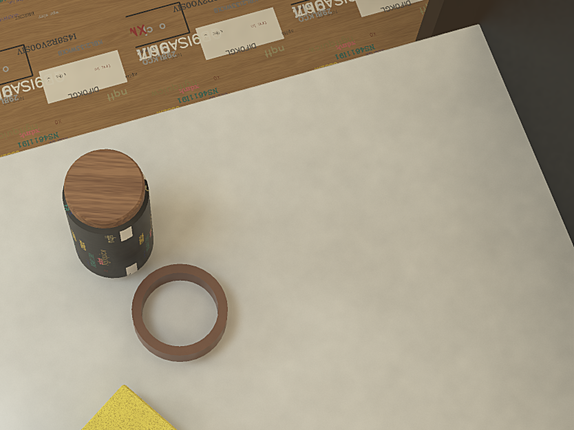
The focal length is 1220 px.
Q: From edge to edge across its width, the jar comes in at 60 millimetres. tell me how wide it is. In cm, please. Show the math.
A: Physical size = 6.0 cm (your figure)
There's nothing to calculate: the width is 6.0 cm.
